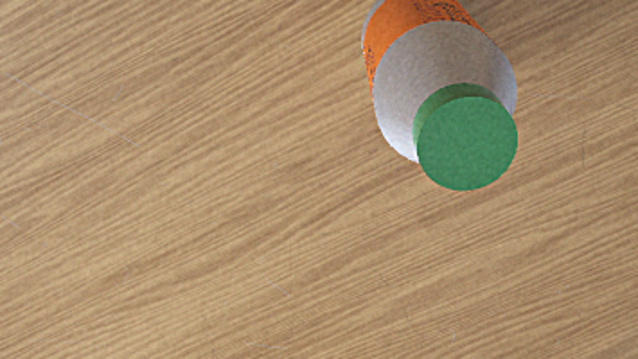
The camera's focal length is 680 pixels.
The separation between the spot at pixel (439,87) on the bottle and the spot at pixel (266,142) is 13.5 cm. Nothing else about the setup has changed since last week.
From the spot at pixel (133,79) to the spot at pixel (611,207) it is 23.3 cm.
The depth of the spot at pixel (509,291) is 34.8 cm.
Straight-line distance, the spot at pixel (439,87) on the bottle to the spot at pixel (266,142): 13.5 cm.
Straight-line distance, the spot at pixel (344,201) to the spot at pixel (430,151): 14.5 cm.
